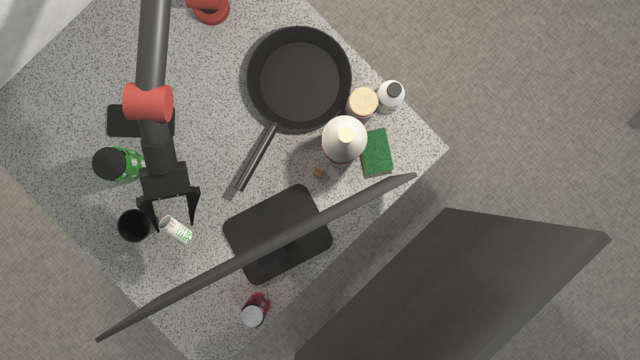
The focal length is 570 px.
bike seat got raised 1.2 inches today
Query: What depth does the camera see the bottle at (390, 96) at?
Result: The bottle at (390, 96) sits about 46.3 inches away.
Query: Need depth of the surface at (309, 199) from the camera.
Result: It's about 51.8 inches away.
